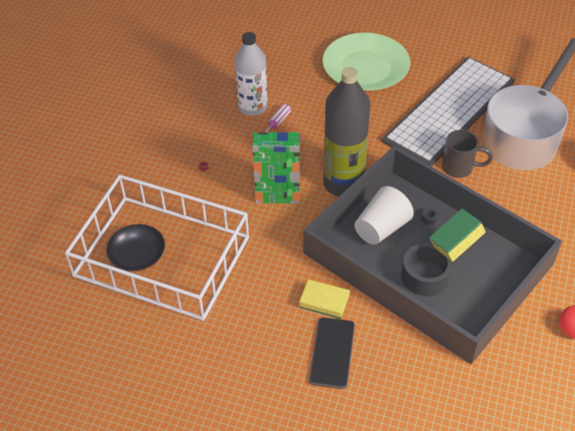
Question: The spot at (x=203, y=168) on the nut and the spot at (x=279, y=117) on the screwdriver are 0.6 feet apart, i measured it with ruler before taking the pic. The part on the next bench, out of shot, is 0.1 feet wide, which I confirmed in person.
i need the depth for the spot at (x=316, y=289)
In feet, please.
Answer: Roughly 4.8 feet

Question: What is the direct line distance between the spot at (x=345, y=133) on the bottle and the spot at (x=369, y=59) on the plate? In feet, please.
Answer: Roughly 1.3 feet

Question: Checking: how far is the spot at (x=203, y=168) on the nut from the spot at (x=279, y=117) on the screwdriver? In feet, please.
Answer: 0.6 feet

